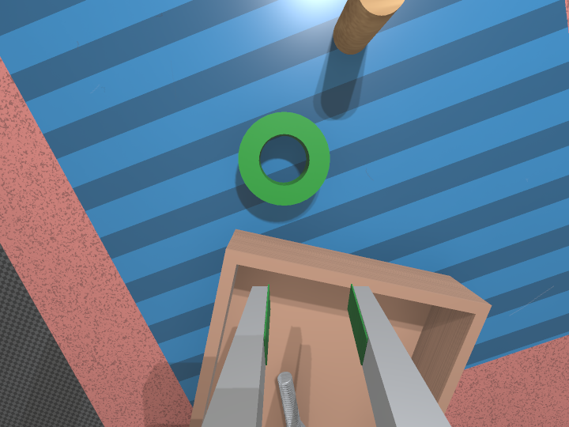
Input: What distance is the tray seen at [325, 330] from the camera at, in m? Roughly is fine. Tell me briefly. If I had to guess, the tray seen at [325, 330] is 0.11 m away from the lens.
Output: The range from the camera to the tray seen at [325, 330] is 0.22 m.
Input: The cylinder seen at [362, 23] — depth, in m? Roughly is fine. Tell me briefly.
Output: In camera coordinates, the cylinder seen at [362, 23] has a depth of 0.14 m.
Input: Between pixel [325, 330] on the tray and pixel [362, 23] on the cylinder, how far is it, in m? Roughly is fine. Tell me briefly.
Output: From pixel [362, 23] on the cylinder to pixel [325, 330] on the tray it is 0.21 m.
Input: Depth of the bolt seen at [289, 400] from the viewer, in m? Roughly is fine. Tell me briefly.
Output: The bolt seen at [289, 400] has a depth from the camera of 0.22 m.
